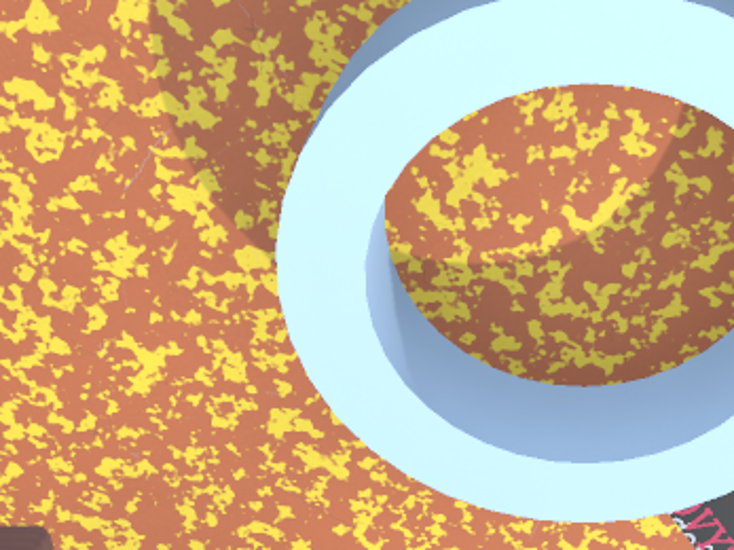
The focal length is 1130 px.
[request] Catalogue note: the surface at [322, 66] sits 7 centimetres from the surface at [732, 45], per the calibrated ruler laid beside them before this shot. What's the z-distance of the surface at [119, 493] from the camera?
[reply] Roughly 25 centimetres
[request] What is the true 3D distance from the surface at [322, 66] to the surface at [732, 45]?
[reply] 7 centimetres
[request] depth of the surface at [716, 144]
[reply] Roughly 19 centimetres
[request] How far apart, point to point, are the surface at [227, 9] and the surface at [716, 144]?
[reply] Roughly 9 centimetres
